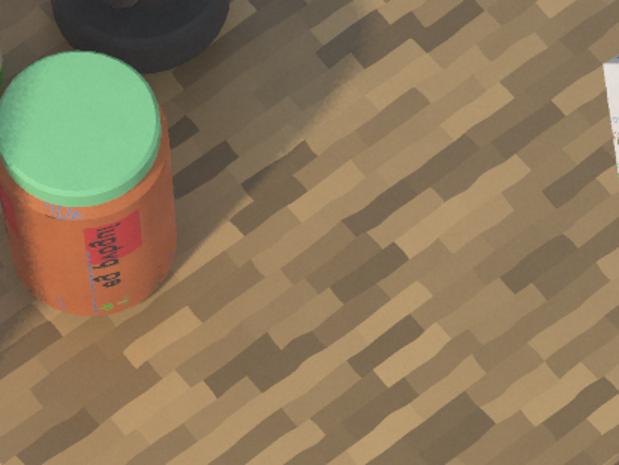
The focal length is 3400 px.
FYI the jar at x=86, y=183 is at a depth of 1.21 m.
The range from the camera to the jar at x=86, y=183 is 1.21 m.
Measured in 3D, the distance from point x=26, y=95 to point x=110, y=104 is 0.03 m.
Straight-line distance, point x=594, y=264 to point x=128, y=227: 0.19 m.
